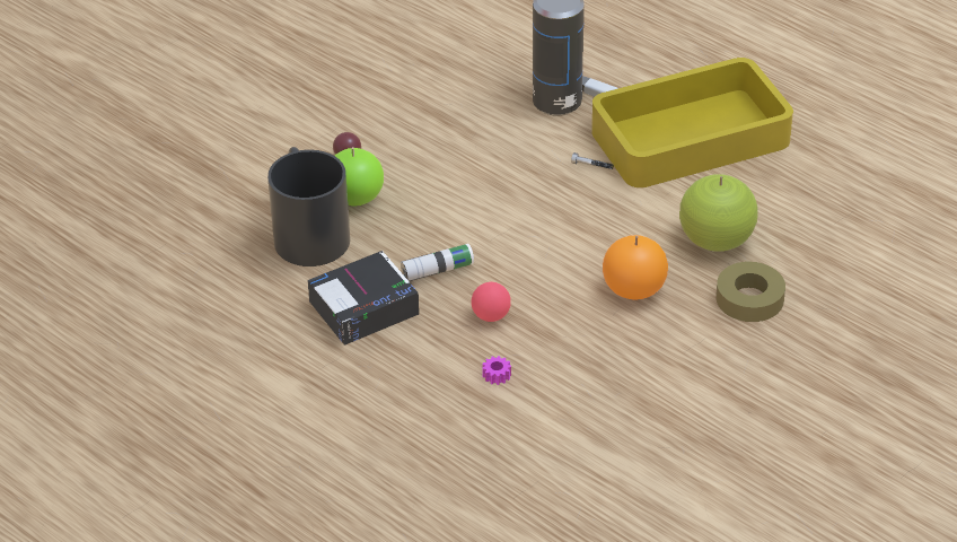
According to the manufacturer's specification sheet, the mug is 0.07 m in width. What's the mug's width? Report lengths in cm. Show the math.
True span ≈ 7.0 cm (given)
There's nothing to calculate: the width is 7.0 cm.
